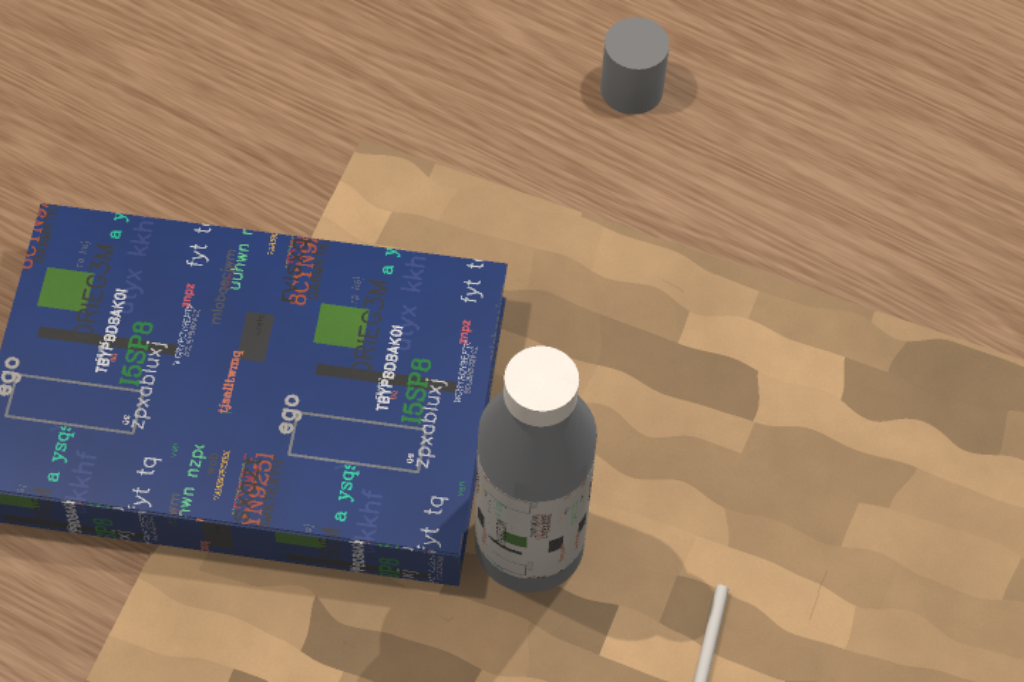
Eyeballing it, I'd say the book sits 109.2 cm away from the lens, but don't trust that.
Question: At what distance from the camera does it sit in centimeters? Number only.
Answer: 115.8

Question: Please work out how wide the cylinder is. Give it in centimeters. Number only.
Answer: 3.1

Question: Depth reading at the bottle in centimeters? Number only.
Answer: 105

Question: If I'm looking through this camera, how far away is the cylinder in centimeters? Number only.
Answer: 124.7

